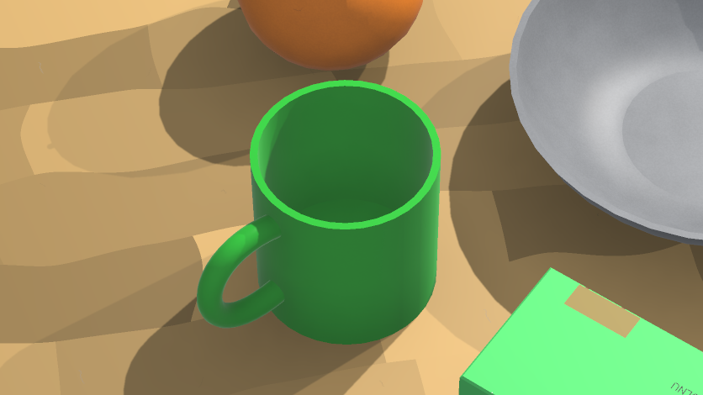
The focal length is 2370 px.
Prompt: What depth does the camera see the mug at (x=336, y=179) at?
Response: The distance between the lens and the mug at (x=336, y=179) is 0.965 m.

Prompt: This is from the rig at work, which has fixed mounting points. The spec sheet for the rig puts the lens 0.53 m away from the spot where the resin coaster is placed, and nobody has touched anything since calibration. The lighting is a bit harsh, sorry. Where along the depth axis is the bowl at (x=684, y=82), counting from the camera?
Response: In camera coordinates, the bowl at (x=684, y=82) has a depth of 1.013 m.

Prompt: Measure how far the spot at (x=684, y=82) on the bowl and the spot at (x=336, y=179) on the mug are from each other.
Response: The spot at (x=684, y=82) on the bowl and the spot at (x=336, y=179) on the mug are 0.161 m apart.

